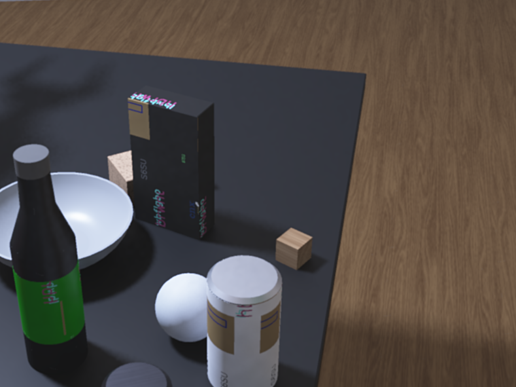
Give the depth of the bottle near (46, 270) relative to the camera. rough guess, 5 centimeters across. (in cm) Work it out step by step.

Physical span ≈ 5.7 cm
Edges: (12, 263), (77, 255)
Span in pixels = √((77 - 12)² + (263 - 255)²) = 65 px
Focal length ≈ 870 px
Depth = focal length × physical span / span in pixels = 870 × 5.7 / 65 = 76.3 cm
